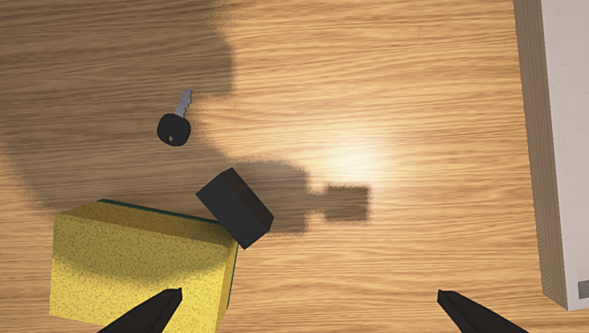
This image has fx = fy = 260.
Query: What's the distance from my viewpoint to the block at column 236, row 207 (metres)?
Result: Roughly 0.158 m
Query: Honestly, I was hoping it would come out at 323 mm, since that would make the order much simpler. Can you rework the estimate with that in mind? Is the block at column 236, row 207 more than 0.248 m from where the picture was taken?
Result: No
